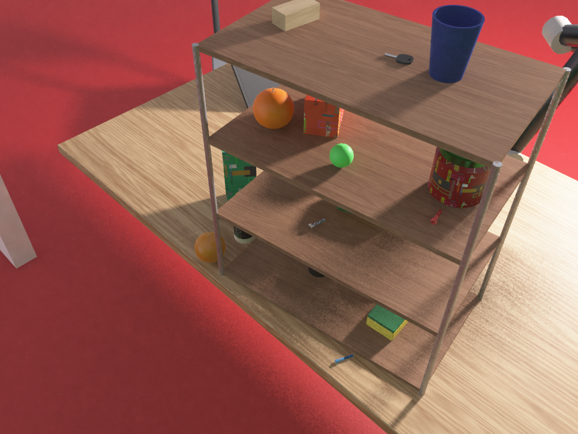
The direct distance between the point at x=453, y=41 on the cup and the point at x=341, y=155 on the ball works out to 25.5 centimeters.
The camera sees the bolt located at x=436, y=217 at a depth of 88.2 centimeters.
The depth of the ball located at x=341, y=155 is 94.7 centimeters.
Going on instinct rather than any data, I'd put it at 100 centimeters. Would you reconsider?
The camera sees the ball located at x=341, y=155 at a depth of 94.7 centimeters.
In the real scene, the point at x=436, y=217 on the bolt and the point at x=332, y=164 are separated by 20.1 centimeters, point to point.
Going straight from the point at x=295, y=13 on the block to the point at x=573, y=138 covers 231 centimeters.
